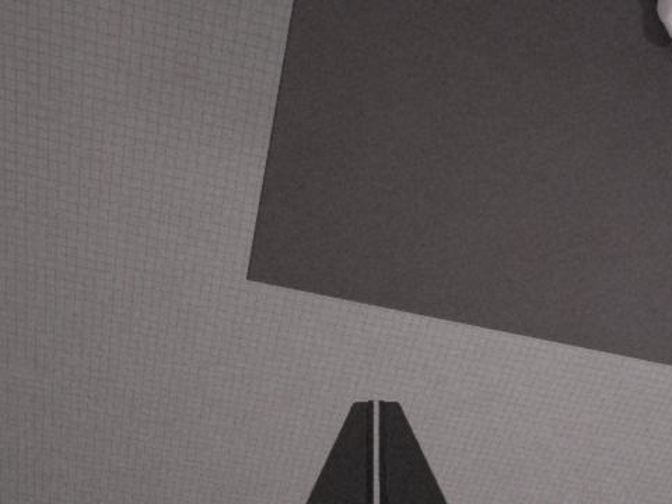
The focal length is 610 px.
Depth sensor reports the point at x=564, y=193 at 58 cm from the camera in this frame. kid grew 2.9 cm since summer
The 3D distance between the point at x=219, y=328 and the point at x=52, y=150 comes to 57.1 cm.
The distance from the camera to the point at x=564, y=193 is 58 cm.
